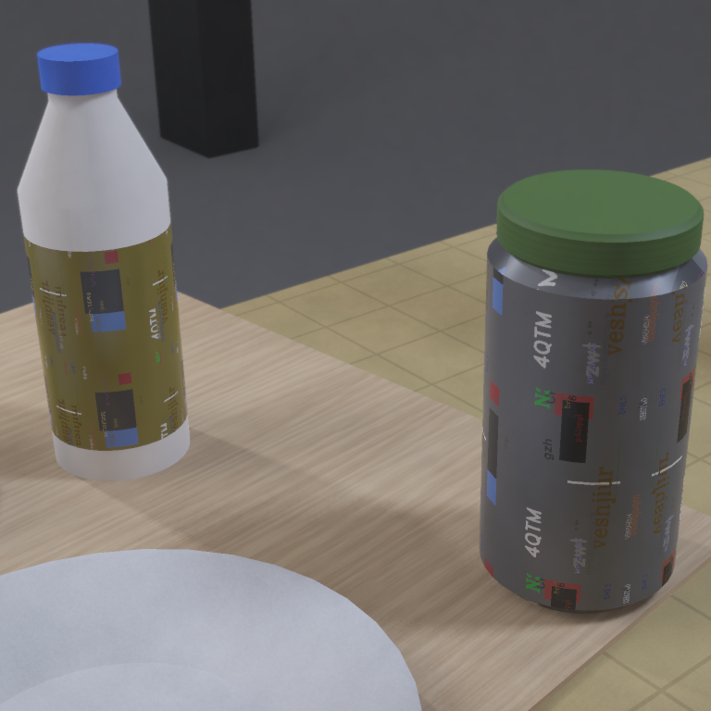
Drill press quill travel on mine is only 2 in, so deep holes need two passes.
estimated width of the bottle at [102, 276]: 2 in
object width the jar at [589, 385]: 3 in
